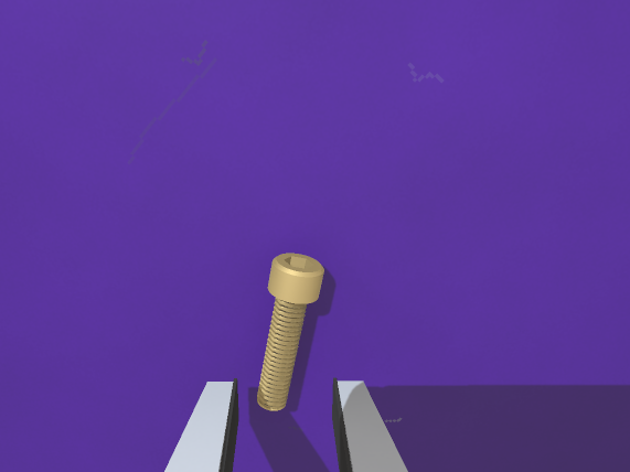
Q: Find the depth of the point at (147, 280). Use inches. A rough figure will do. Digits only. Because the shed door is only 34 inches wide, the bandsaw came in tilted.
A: 5
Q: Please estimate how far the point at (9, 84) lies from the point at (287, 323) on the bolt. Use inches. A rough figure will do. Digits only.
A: 3
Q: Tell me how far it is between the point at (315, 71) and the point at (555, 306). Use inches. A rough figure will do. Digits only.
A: 3
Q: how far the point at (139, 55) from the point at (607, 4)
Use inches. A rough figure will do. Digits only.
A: 4
